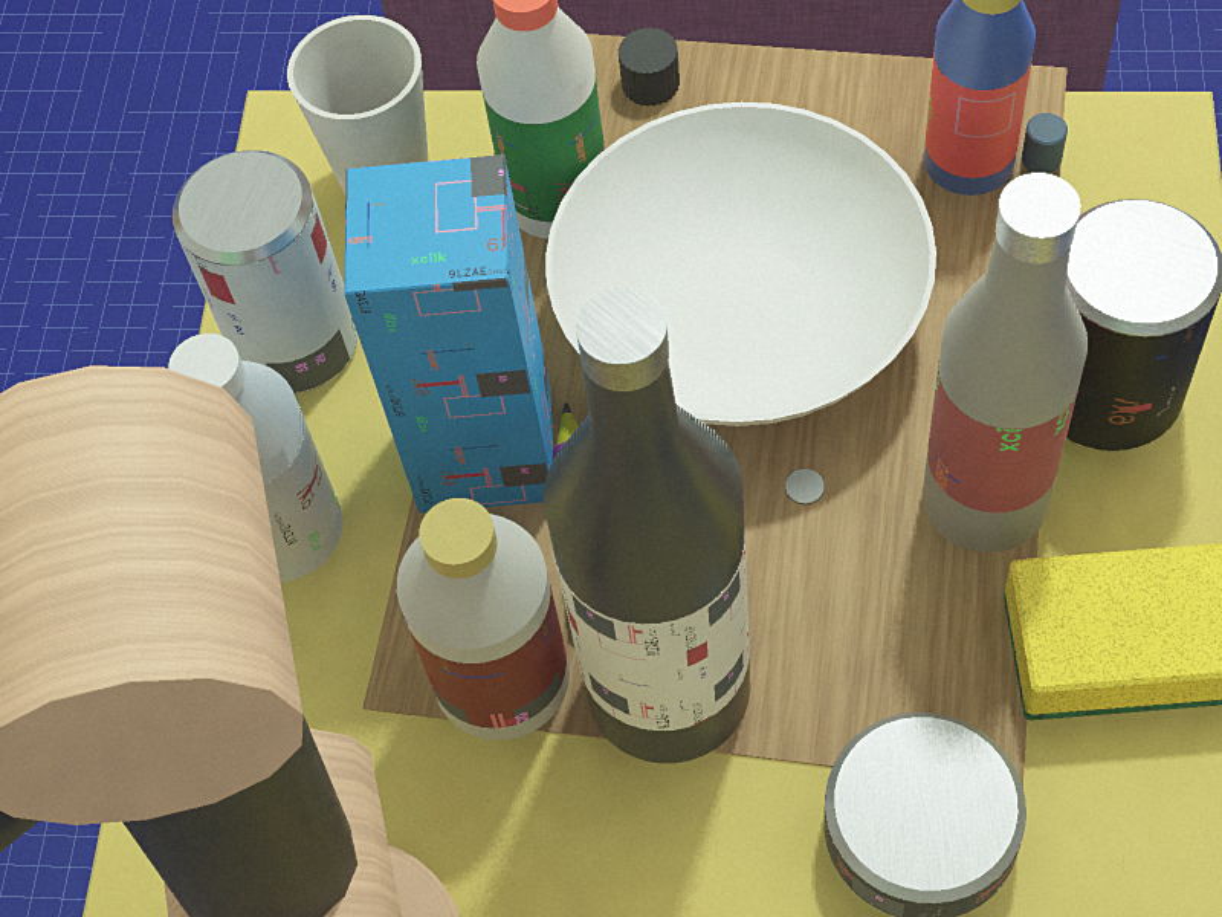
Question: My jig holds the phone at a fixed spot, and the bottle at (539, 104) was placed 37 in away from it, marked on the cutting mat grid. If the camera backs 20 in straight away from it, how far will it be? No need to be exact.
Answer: 57 in.

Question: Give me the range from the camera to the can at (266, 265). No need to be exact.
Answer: 36 in.

